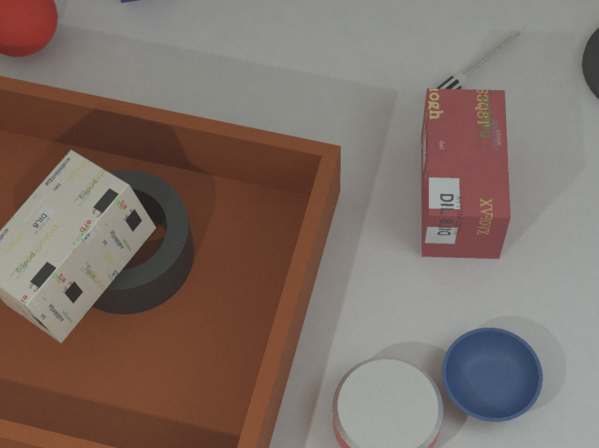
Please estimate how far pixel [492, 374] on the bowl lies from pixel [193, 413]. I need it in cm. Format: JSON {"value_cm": 24.1}
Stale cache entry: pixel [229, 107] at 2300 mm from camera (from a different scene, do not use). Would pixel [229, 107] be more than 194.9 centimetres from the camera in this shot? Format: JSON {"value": false}
